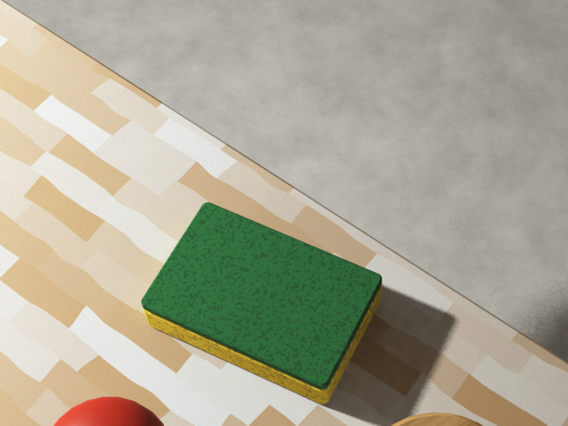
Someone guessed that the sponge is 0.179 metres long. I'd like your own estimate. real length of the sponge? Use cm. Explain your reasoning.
Depth: about 57.8 cm
Edge pixels: (169, 256), (358, 342)
Size in the image = sqrt((358 - 169)^2 + (342 - 256)^2) = 208 px
Focal length: about 1120 px
Real size = depth * size in the image / focal length = 57.8 * 208 / 1120 = 10.7 cm
